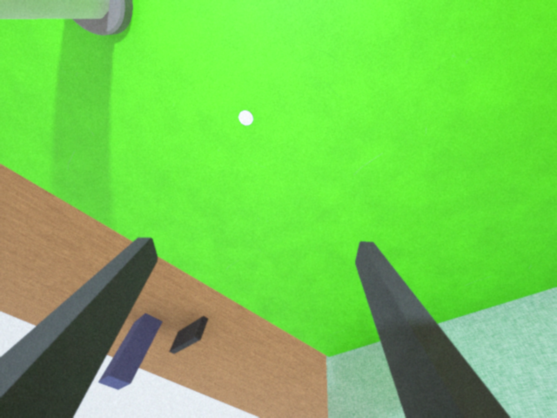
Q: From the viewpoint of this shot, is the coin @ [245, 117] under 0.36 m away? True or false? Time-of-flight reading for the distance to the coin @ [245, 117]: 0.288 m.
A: True.
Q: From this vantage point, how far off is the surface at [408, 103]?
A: 0.26 m.
